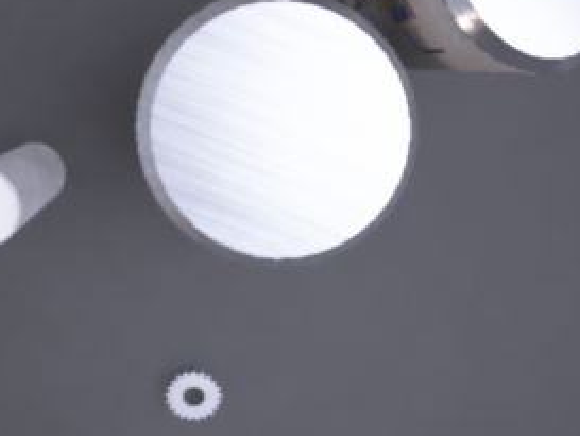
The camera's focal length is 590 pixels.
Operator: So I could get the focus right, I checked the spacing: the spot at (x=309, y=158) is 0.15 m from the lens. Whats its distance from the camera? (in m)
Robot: 0.15 m
